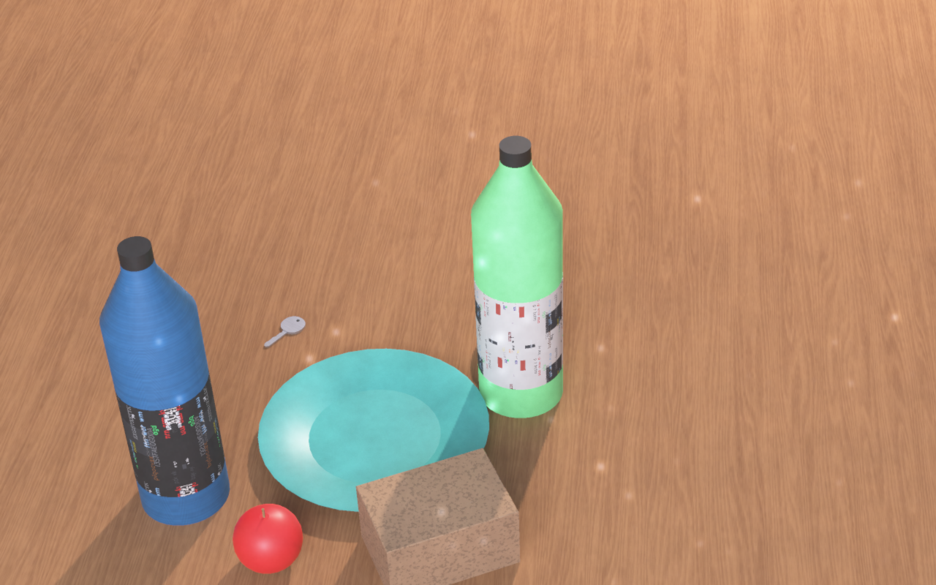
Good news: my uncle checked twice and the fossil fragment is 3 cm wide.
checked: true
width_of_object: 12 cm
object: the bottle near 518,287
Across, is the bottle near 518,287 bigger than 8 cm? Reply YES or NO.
YES
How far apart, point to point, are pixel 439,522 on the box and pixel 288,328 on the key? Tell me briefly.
Straight line: 55 cm.
